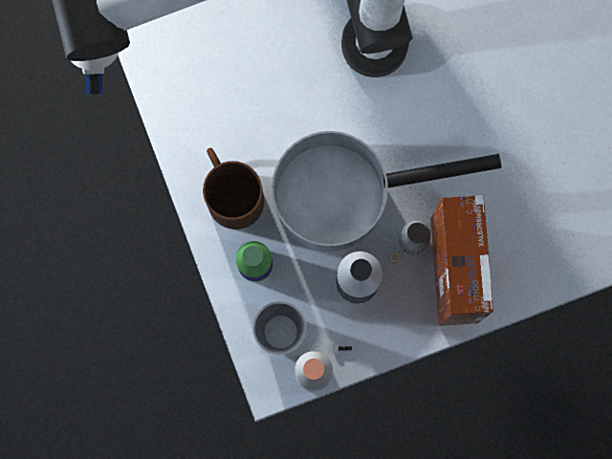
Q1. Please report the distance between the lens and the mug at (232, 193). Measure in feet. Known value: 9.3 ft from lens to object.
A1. 9.3 ft

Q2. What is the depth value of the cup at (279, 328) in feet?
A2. around 9.2 ft

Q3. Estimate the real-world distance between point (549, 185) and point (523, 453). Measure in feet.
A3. around 3.4 ft

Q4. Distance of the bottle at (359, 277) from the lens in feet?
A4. around 8.5 ft

